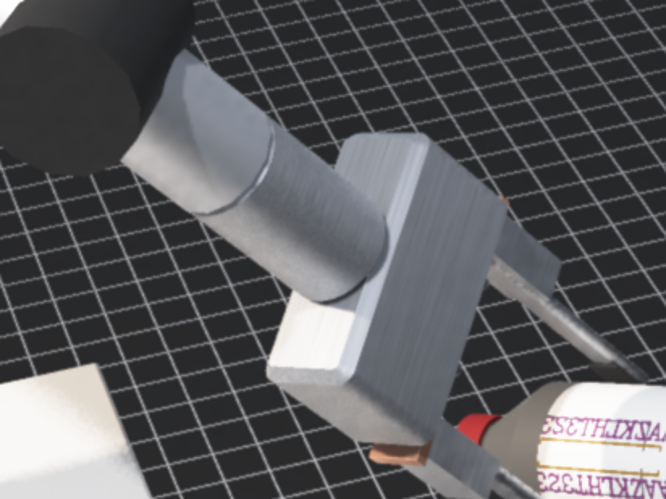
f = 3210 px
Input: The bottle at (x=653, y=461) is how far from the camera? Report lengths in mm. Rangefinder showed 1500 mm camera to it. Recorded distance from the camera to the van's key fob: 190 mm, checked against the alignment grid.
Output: 1500
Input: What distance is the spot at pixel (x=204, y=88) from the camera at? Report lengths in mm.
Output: 1302
